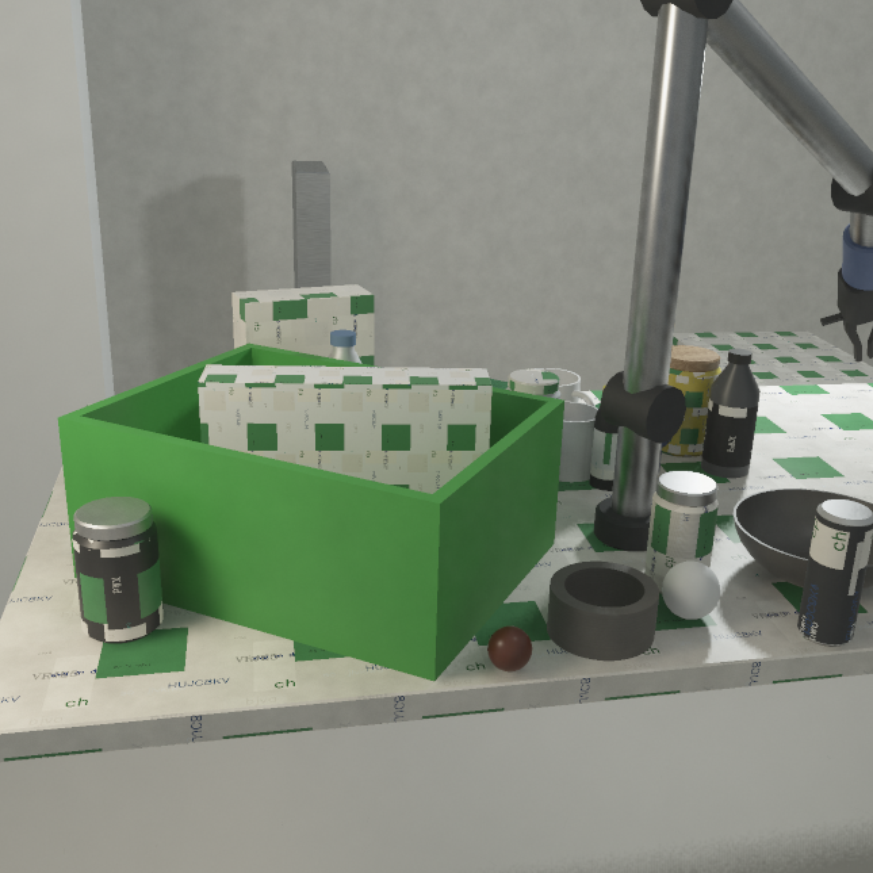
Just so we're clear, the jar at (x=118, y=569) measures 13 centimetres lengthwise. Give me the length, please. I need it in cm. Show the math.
Real span ~ 13.0 cm (as stated)
There's nothing to calculate: the length is 13.0 cm.
